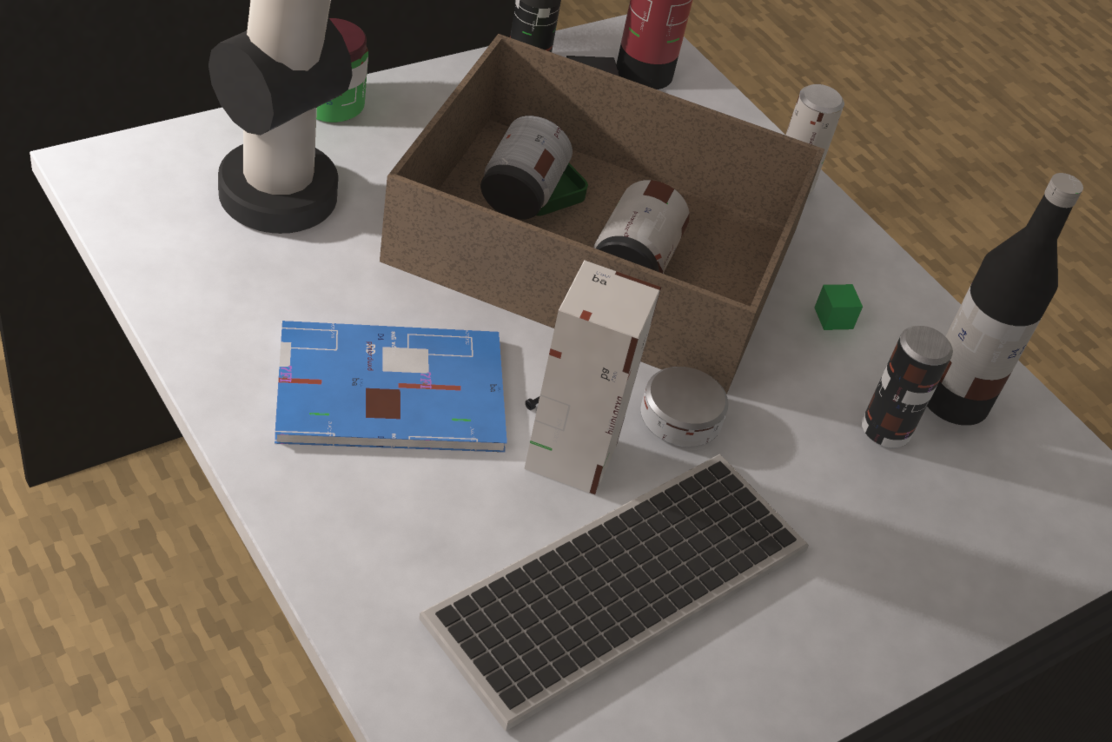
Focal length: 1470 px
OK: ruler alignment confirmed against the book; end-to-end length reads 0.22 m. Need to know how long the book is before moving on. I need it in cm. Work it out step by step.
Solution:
Actual size ≈ 22.0 cm (your figure)
No estimate is needed, so the answer is 22.0 cm.
